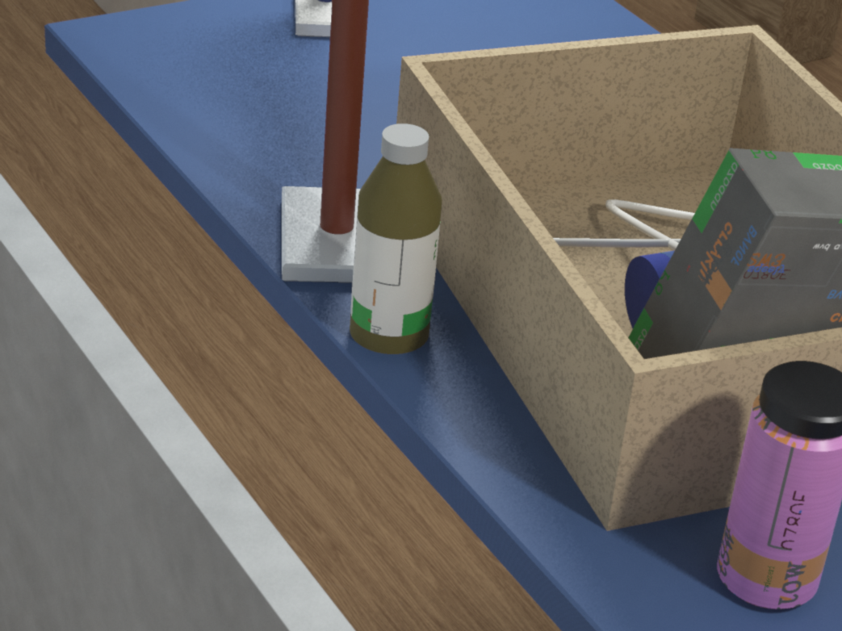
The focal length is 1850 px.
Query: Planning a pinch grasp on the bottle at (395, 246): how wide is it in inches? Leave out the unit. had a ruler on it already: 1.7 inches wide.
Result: 1.7
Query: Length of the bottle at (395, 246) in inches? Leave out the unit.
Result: 5.1
